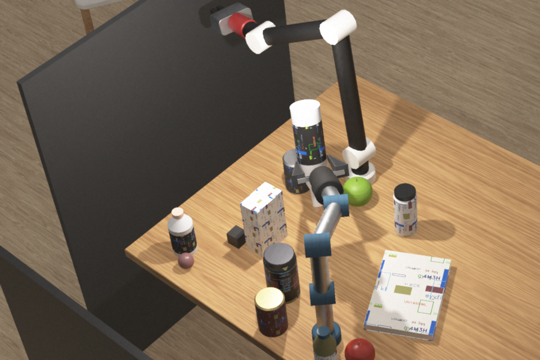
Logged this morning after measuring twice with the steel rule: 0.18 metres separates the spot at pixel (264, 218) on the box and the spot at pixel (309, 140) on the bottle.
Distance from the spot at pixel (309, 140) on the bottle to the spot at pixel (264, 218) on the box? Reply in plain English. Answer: I'll go with the given 0.18 metres.
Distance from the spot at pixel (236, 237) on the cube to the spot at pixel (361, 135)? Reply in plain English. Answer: Straight line: 0.34 metres.
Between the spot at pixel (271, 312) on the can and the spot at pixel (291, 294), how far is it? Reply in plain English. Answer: 0.1 metres
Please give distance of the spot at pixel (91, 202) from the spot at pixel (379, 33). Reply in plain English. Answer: Straight line: 1.56 metres.
